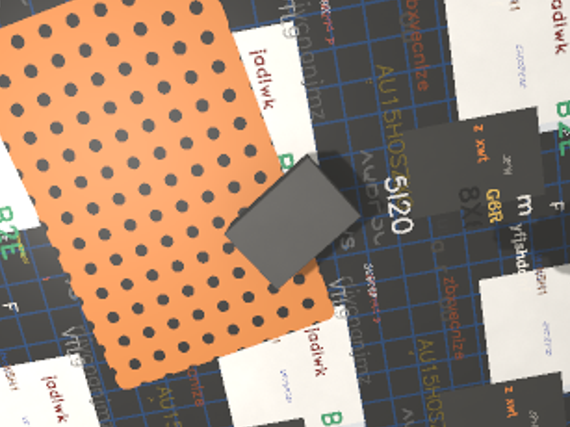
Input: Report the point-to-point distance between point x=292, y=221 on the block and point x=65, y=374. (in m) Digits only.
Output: 0.263
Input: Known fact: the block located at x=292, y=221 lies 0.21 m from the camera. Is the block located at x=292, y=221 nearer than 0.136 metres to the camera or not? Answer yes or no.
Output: No.
